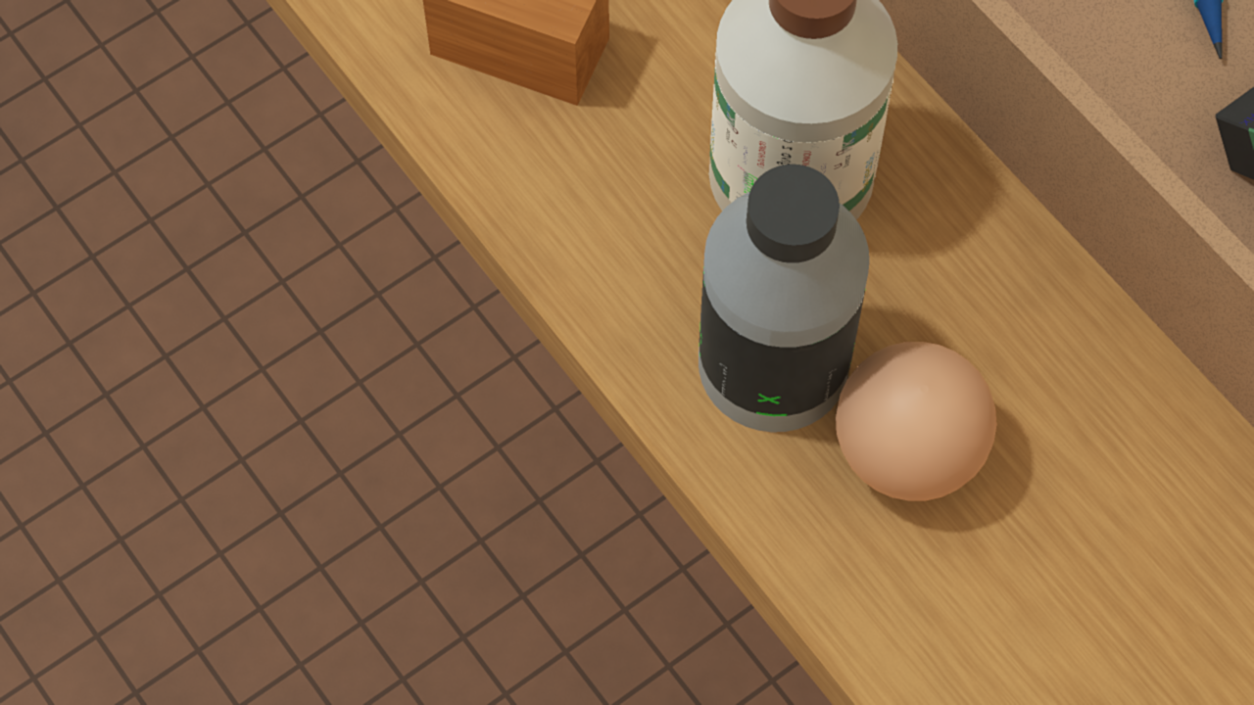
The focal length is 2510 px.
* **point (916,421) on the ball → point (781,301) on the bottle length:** 0.07 m
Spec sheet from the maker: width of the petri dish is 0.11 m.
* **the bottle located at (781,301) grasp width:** 0.05 m
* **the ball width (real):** 0.06 m
